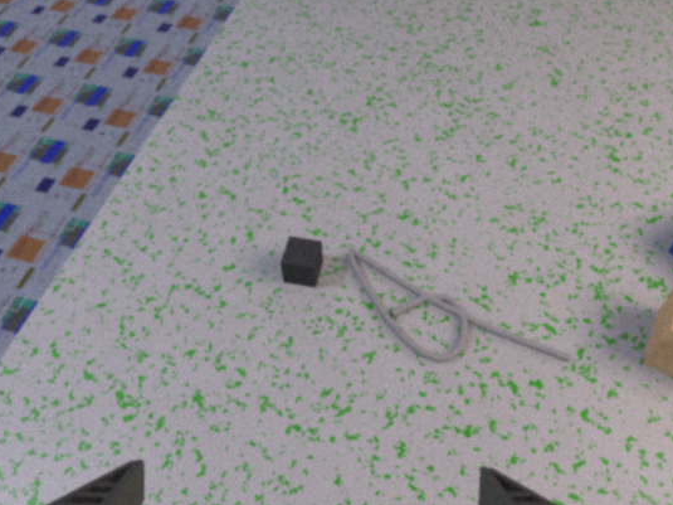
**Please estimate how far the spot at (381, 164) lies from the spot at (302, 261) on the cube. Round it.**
Around 13 centimetres.

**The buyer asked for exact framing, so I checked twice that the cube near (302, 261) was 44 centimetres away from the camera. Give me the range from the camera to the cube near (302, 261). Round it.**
44 centimetres.

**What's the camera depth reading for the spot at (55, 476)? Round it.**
Around 38 centimetres.

